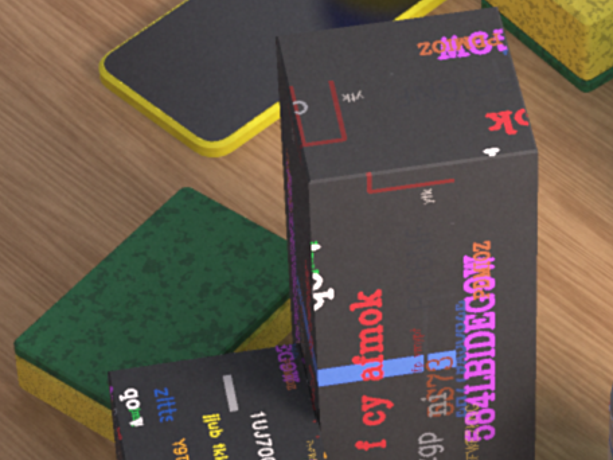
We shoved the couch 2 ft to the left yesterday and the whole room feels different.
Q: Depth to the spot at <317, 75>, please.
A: The range from the camera to the spot at <317, 75> is 4.3 ft.
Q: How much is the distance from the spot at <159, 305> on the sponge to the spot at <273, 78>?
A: In the real scene, the spot at <159, 305> on the sponge and the spot at <273, 78> are separated by 0.5 ft, point to point.
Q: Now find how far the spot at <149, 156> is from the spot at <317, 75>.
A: Between the spot at <317, 75> and the spot at <149, 156>, the distance is 0.8 ft.
